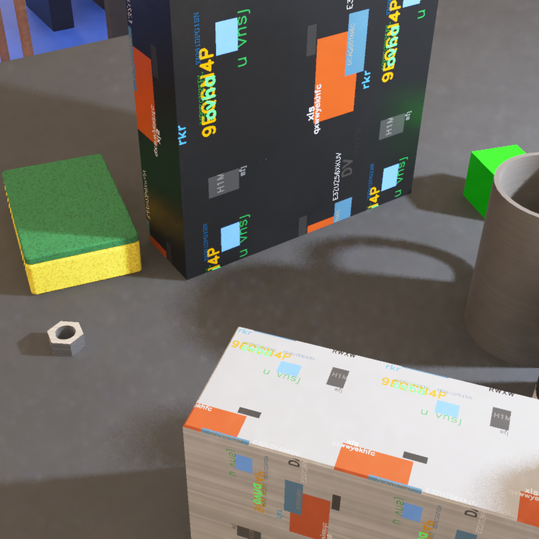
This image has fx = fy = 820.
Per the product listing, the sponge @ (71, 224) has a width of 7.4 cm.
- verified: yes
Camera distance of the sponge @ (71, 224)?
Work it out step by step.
Real span ~ 7.4 cm (your figure)
Edge pixels: (15, 233), (126, 209)
Span in the image = sqrt((126 - 15)**2 + (233 - 209)**2) = 114 px
Depth = focal length * real span / span in the image = 820 * 7.4 / 114 = 53.2 cm
